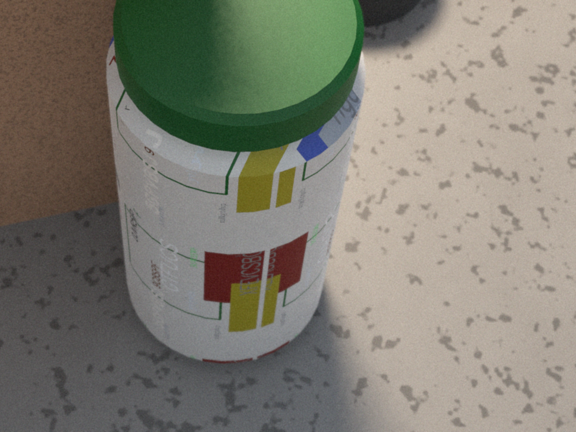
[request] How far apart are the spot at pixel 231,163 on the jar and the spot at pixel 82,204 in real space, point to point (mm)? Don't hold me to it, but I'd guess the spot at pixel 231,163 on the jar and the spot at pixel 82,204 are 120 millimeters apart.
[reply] The distance is about 142 millimeters.
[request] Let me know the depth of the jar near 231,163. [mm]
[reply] Around 291 millimeters.
